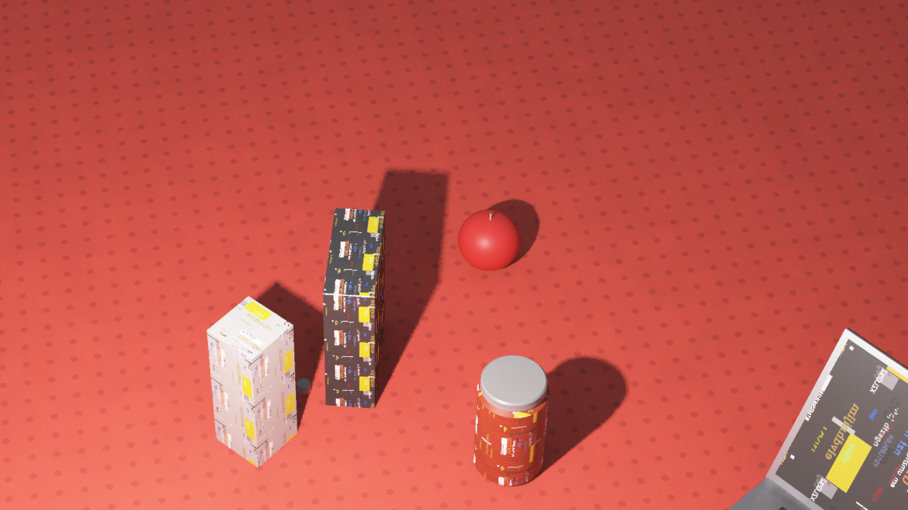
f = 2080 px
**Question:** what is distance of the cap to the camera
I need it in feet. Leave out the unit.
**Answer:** 8.5

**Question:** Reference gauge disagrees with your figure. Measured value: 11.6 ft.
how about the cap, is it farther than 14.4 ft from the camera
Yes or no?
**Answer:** no

